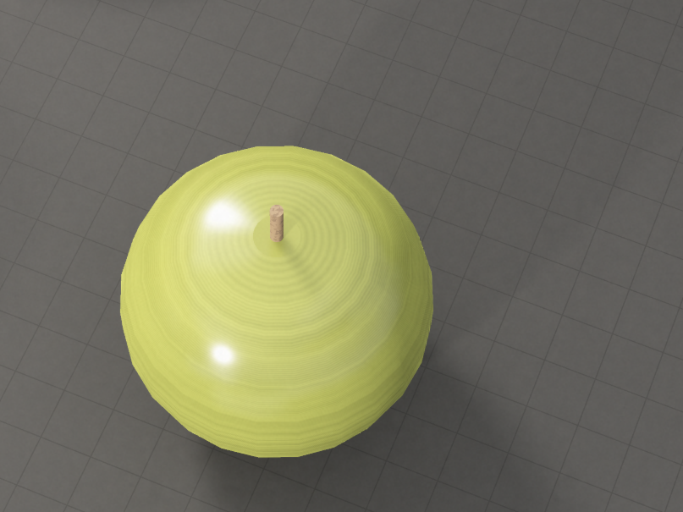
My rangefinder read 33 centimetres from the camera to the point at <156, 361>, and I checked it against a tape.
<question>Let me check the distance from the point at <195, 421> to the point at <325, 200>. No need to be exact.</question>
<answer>~4 centimetres</answer>
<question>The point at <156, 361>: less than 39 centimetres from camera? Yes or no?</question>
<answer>yes</answer>
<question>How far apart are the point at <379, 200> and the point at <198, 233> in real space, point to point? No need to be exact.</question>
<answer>~3 centimetres</answer>
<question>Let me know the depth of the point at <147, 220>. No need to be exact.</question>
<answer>~34 centimetres</answer>
